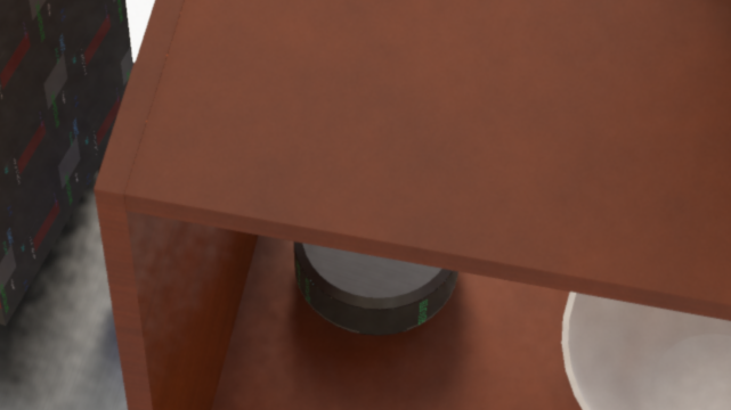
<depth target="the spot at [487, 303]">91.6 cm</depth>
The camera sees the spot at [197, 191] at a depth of 64.5 cm.
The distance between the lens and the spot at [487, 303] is 91.6 cm.
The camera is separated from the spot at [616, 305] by 89.6 cm.
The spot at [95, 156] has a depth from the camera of 94.8 cm.
